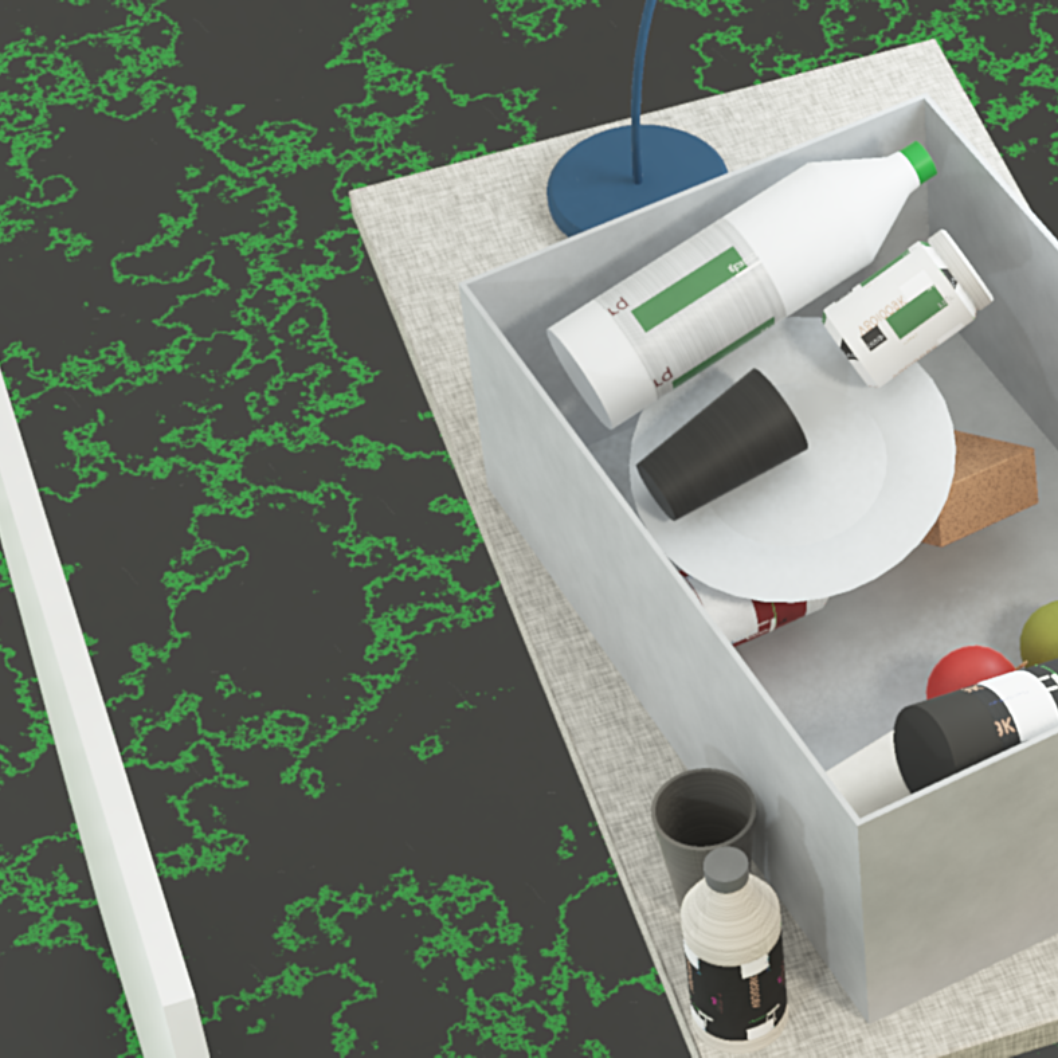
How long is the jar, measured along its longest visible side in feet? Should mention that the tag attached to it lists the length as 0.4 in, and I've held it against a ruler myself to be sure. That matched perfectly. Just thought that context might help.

Roughly 0.4 feet. The 0.4 in figure must have the wrong number or unit.

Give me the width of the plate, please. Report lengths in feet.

Approx. 0.8 feet.

